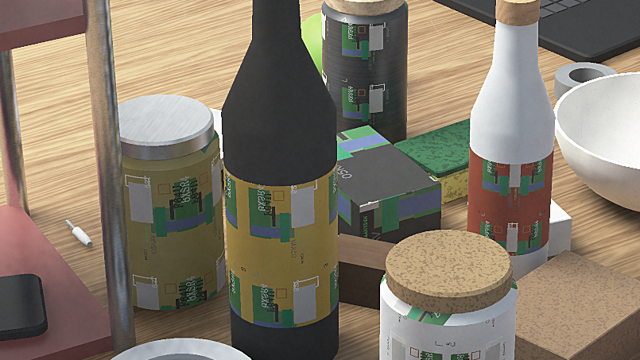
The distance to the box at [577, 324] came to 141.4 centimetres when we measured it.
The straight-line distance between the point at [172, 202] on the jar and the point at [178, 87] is 47 centimetres.
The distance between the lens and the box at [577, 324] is 141.4 centimetres.
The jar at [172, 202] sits 146.1 centimetres from the camera.
